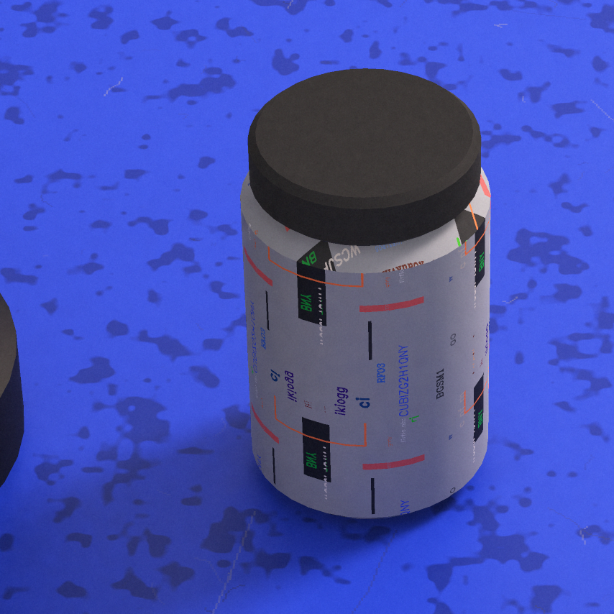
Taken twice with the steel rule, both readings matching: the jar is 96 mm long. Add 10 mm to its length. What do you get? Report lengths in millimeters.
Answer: 106 mm
